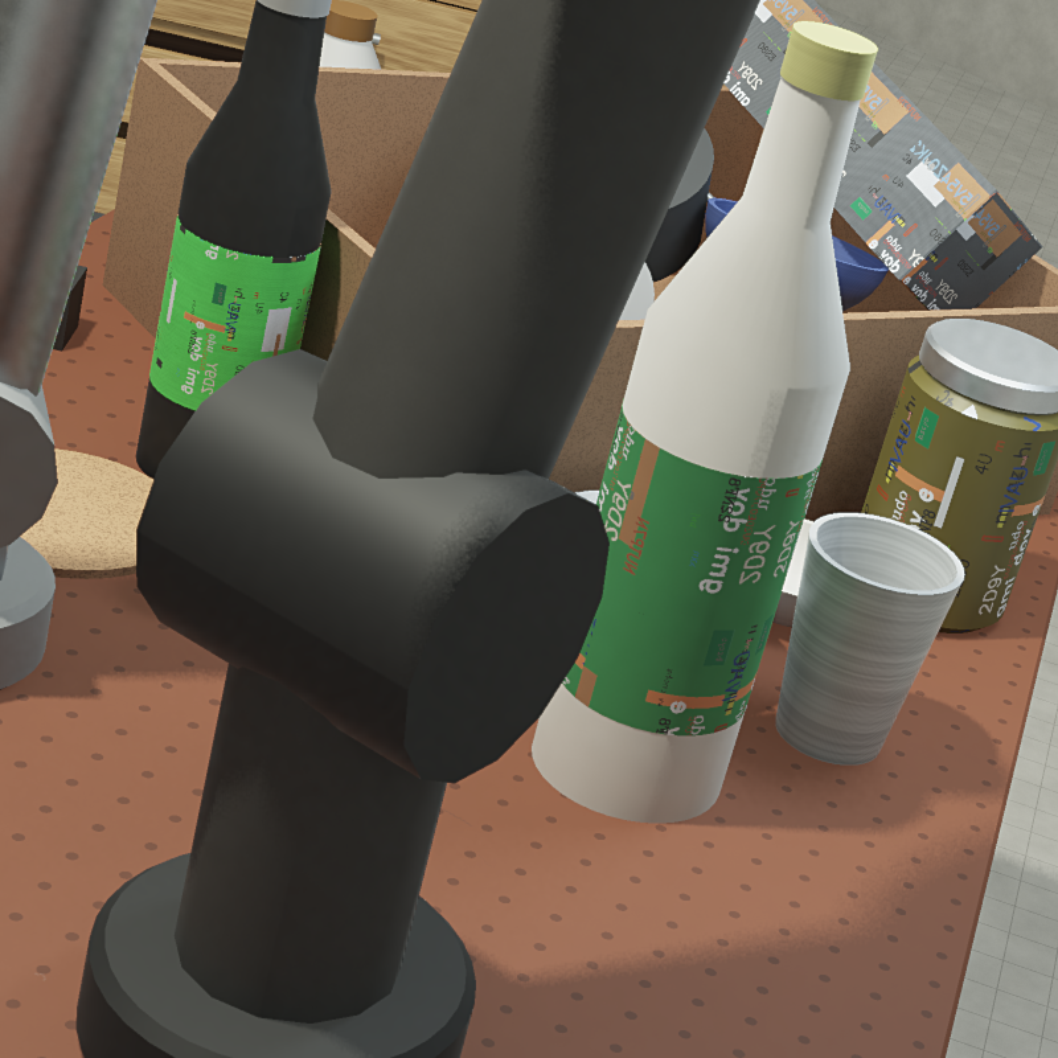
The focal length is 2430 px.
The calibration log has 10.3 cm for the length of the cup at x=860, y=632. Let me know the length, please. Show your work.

True size = 10.3 cm (as stated)
No estimate is needed, so the answer is 10.3 cm.
